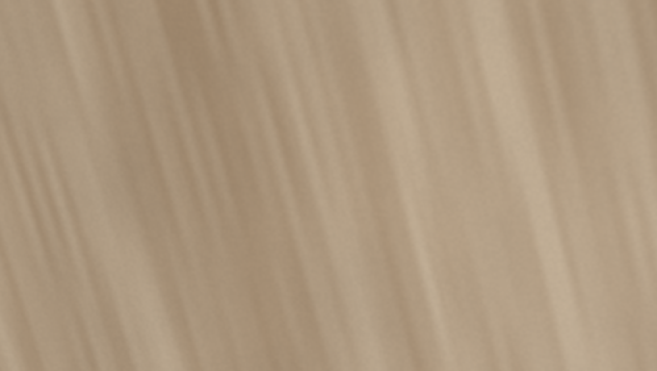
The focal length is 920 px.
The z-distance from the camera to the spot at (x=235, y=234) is 15.3 cm.
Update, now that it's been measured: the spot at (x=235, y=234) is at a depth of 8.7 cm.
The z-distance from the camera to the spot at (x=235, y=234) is 8.7 cm.
